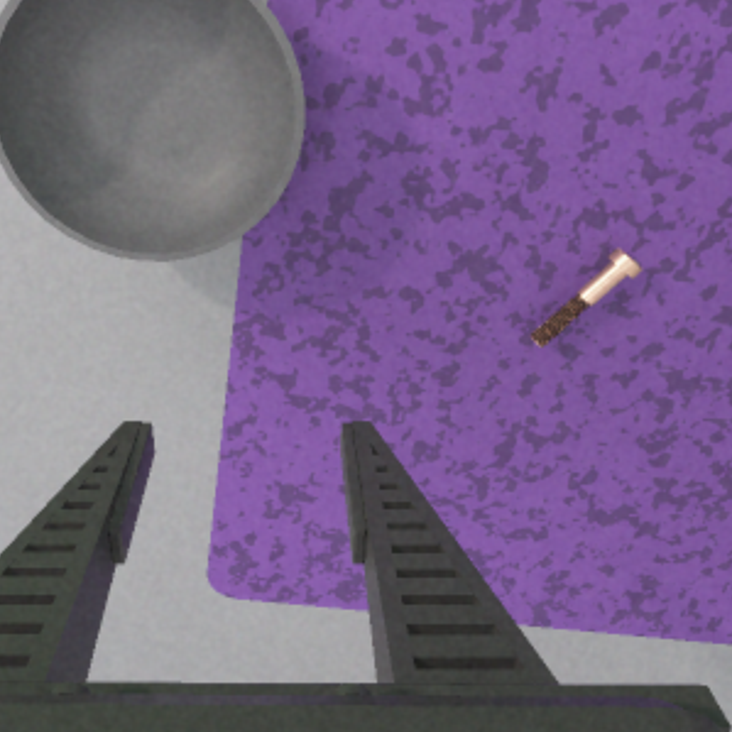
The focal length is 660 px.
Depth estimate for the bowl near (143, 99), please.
21.8 centimeters

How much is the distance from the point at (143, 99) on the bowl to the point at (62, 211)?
5 centimeters

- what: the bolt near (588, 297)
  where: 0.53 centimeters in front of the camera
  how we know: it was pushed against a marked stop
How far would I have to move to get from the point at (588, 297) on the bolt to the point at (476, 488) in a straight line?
11.1 centimeters

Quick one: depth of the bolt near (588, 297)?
Roughly 27.7 centimeters. The 0.53 centimeters figure must have the wrong number or unit.

